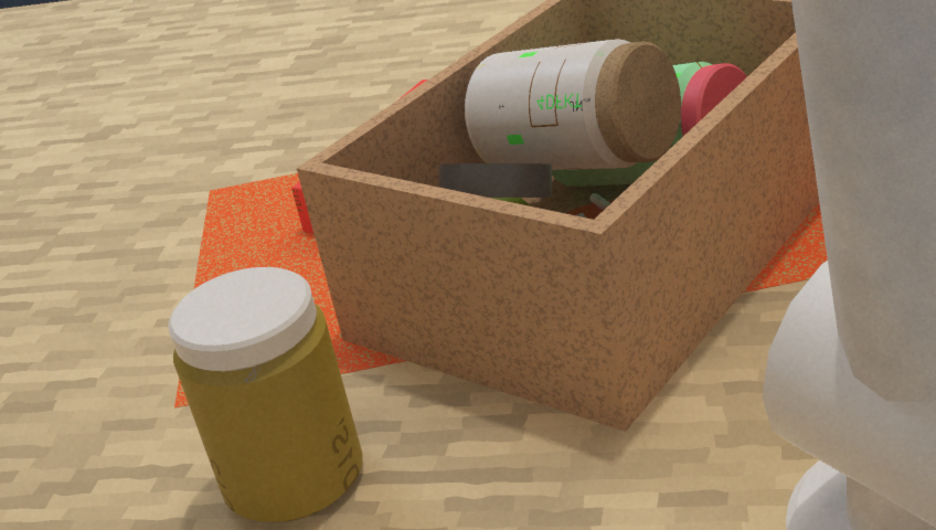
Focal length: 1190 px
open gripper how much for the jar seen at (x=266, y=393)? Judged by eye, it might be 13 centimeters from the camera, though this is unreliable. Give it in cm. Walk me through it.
Depth ≈ 57.9 cm
Endpoints: (194, 421), (337, 369)
Size in the image = √((337 − 194)² + (421 − 369)²) = 152 px
True size = depth × size in the image / focal length = 57.9 × 152 / 1190 = 7.4 cm
